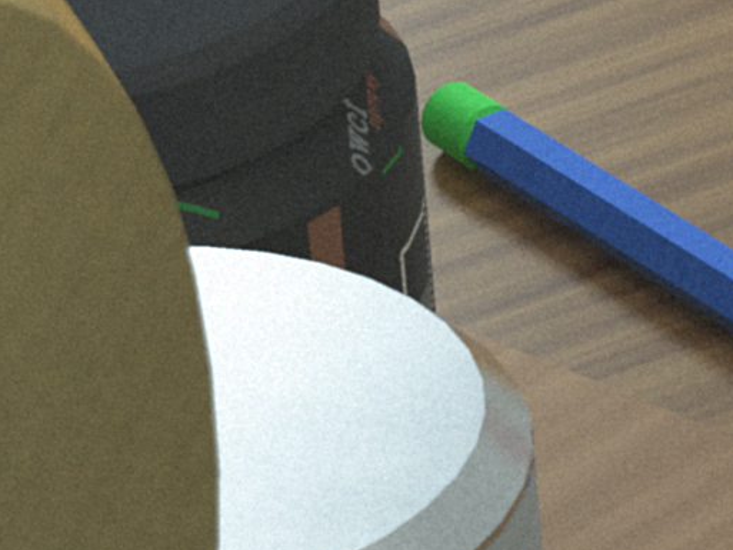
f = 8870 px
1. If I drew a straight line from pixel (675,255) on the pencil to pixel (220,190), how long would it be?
15.2 cm
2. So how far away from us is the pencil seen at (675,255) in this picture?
102.5 cm
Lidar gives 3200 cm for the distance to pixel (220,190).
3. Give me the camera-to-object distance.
I think there's been a mix-up: it looks like 88.2 cm, not 3200 cm.
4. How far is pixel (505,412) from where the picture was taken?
79 cm
